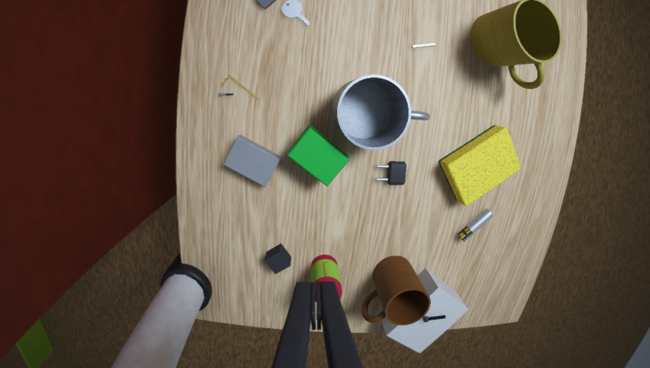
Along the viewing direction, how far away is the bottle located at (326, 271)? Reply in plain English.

I'd say 43.1 centimetres.

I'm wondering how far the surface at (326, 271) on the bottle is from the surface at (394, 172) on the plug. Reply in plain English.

About 16.9 centimetres apart.

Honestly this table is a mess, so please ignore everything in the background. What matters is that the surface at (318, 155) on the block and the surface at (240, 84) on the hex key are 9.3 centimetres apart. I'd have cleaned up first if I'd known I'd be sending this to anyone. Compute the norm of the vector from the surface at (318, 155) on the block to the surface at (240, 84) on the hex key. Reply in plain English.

9.3 centimetres, as you mentioned.

